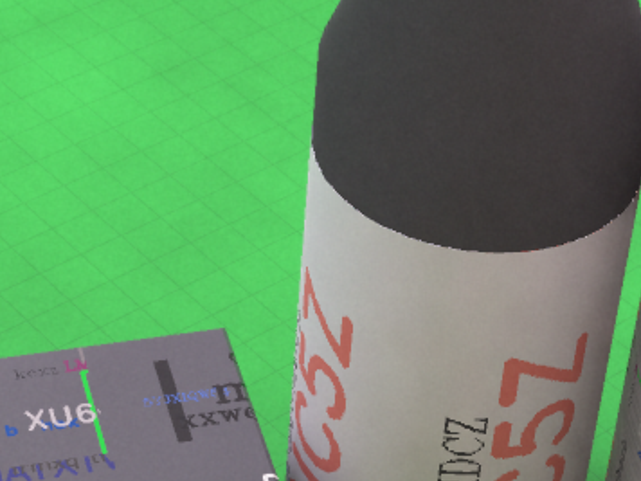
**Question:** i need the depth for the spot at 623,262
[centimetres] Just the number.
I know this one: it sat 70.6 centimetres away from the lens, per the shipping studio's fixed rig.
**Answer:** 70.6

